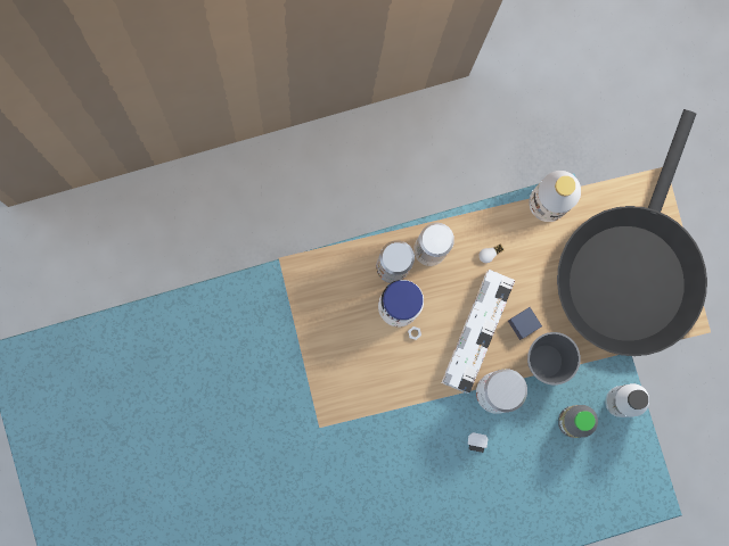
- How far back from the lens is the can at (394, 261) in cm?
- 234 centimetres
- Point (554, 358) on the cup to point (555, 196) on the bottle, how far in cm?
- 28 centimetres
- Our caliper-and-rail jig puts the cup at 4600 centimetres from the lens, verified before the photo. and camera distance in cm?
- Roughly 246 centimetres. The 4600 centimetres figure must have the wrong number or unit.
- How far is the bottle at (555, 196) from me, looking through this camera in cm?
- 235 centimetres
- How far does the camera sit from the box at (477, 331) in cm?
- 243 centimetres
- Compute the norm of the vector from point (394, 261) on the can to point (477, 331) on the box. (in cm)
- 20 centimetres
